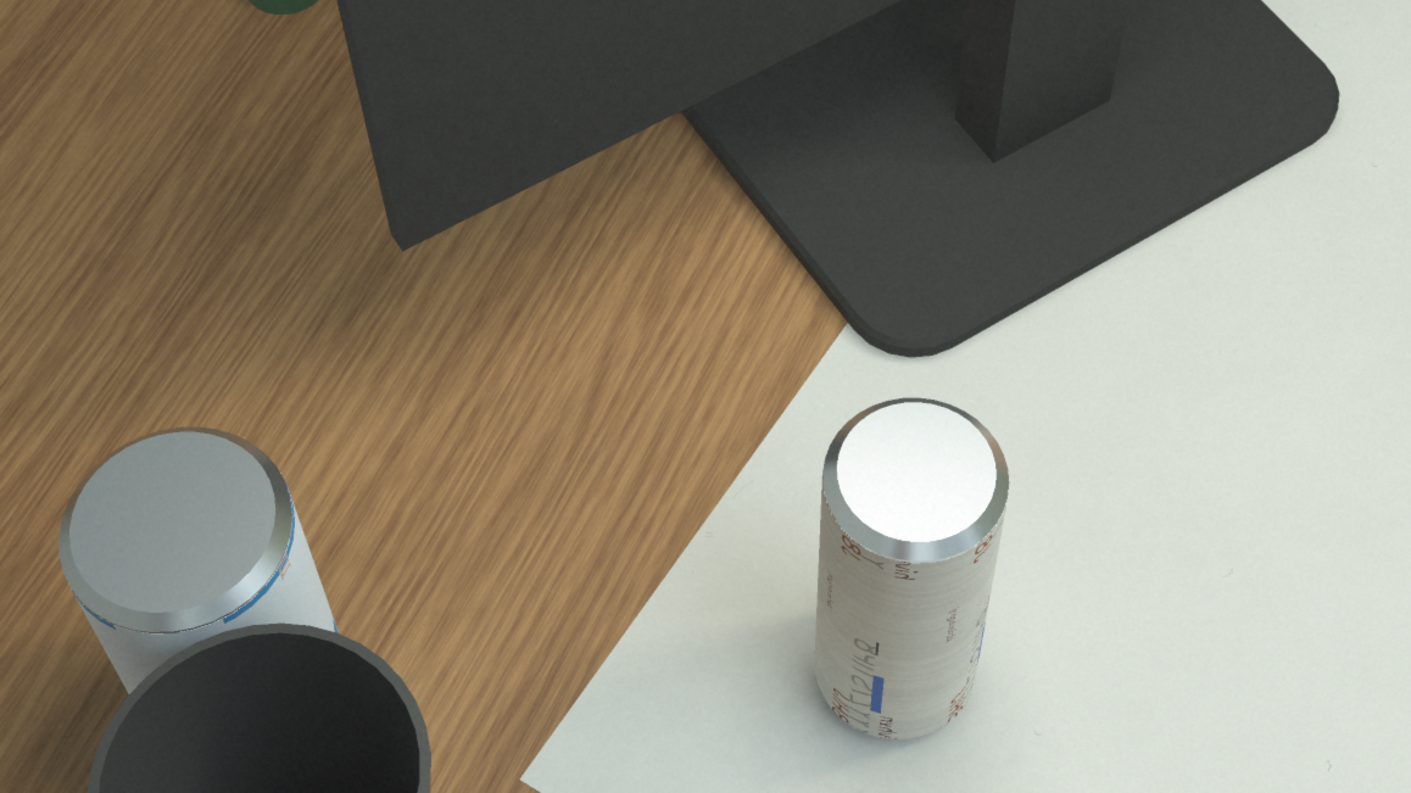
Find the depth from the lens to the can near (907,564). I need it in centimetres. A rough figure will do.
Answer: approximately 65 centimeters
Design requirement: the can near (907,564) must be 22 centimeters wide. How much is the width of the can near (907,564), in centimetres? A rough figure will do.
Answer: approximately 5 centimeters
